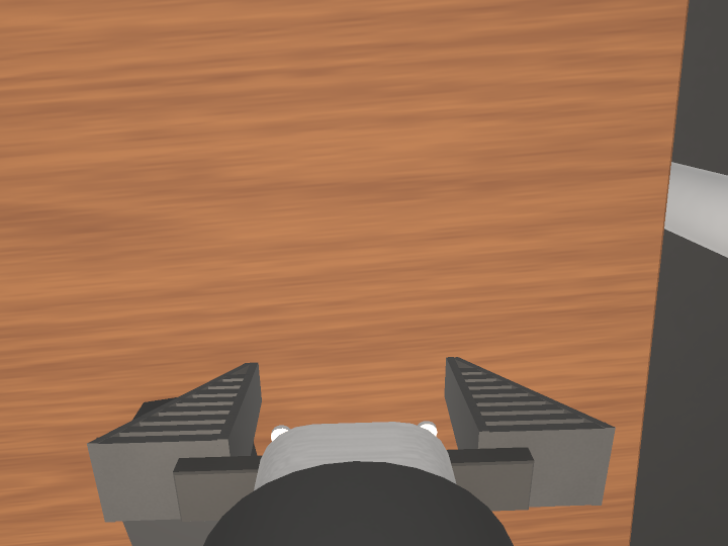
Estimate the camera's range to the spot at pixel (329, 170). 26.5 centimeters
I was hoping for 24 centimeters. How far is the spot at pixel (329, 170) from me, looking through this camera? 26.5 centimeters
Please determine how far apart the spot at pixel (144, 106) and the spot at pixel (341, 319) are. 14.3 centimeters
